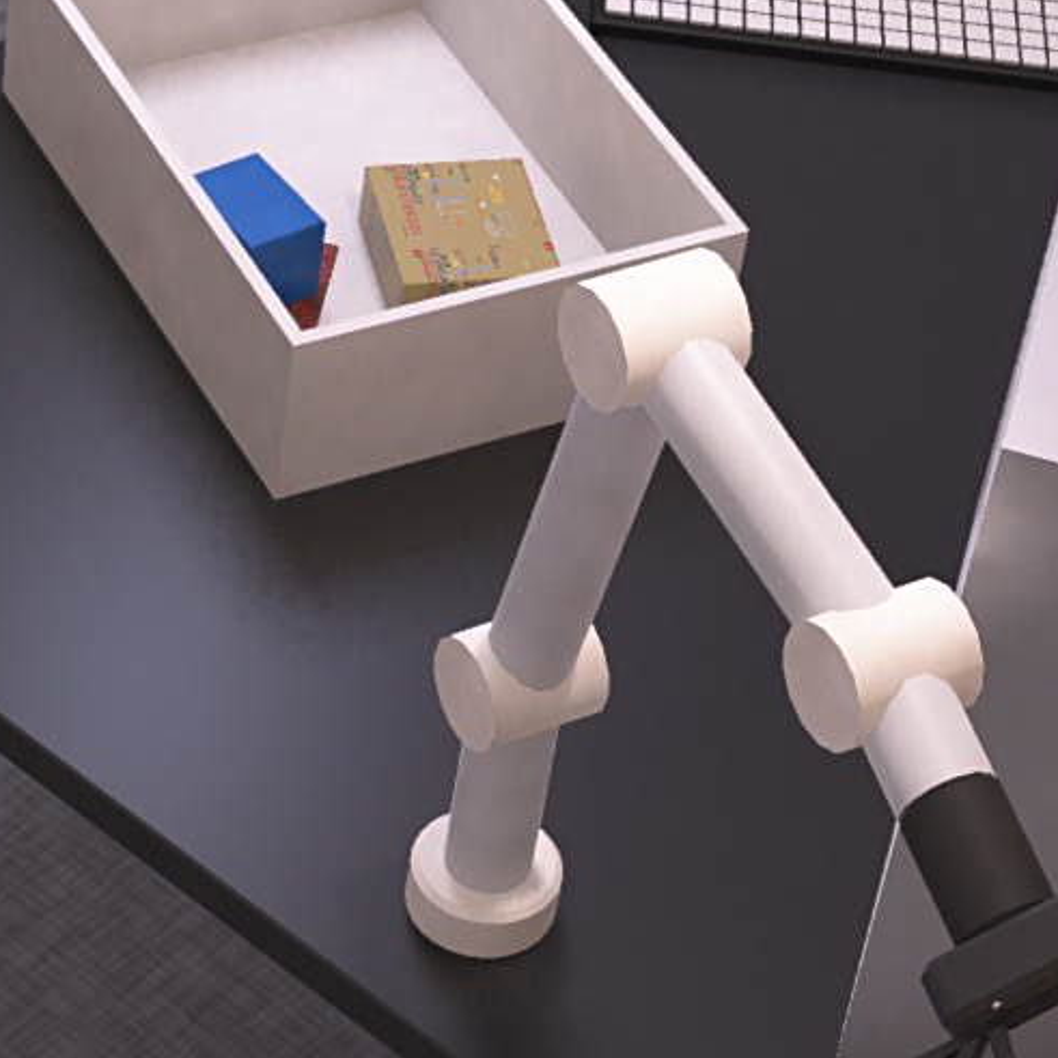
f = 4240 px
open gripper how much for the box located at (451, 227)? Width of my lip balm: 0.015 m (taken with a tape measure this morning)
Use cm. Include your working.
Depth ≈ 261.4 cm
Edges: (365, 241), (534, 198)
Size in the image = √((534 - 365)² + (241 - 198)²) = 174 px
Real size = depth · size in the image / focal length = 261.4 · 174 / 4240 = 10.7 cm
